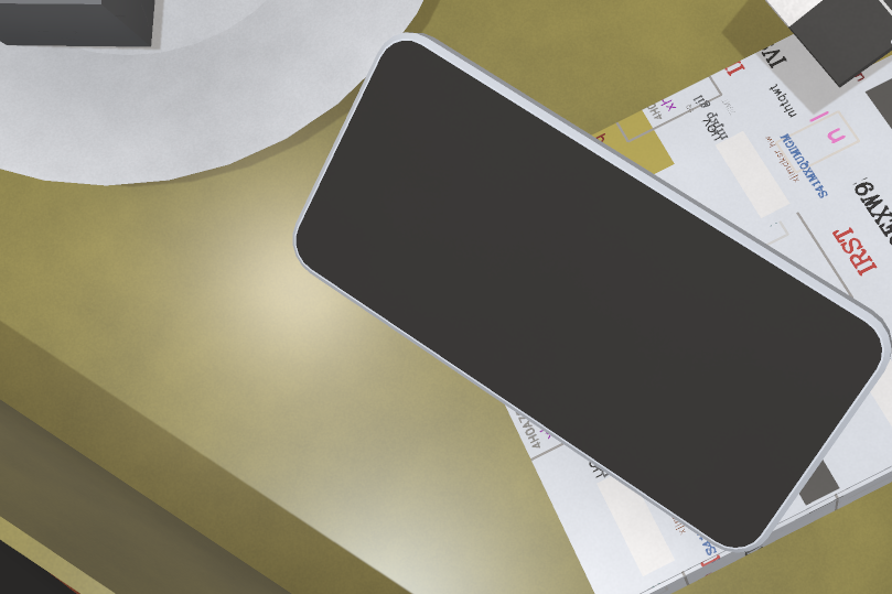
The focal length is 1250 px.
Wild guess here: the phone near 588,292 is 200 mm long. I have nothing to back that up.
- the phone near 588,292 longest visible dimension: 151 mm
